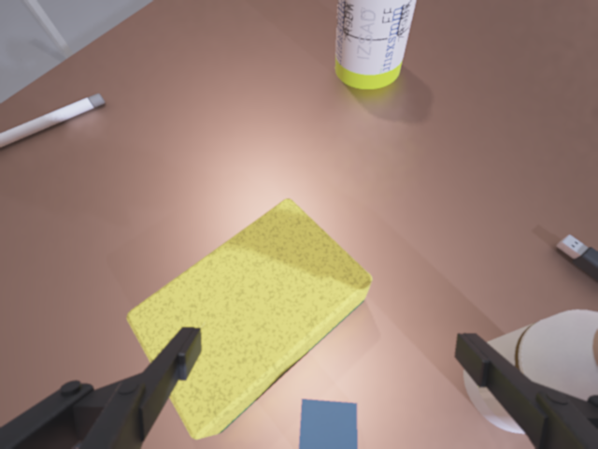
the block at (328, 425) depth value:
14.4 centimetres
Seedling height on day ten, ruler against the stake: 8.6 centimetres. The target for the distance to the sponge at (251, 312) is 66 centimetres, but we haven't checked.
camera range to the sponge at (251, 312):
16.1 centimetres
